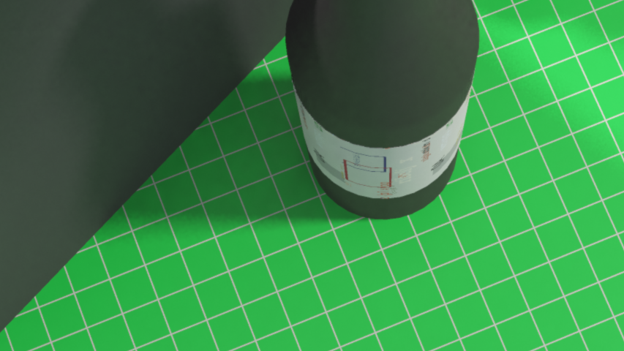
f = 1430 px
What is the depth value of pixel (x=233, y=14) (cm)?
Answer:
I'd say 51.9 cm.
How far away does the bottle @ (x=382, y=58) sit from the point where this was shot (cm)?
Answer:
40.6 cm or so.
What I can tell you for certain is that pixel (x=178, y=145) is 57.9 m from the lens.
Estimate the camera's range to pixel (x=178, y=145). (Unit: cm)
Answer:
That 57.9 m doesn't fit this picture. I'd estimate 57.9 cm.
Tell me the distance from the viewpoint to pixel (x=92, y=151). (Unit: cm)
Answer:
Around 50.3 cm.
